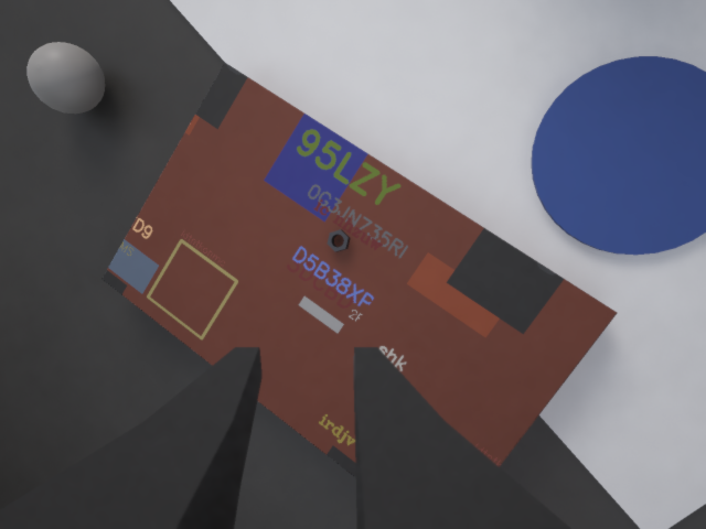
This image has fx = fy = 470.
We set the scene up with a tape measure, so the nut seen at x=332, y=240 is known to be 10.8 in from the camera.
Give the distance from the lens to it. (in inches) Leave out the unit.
10.8
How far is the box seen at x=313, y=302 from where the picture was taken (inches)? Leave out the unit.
11.1
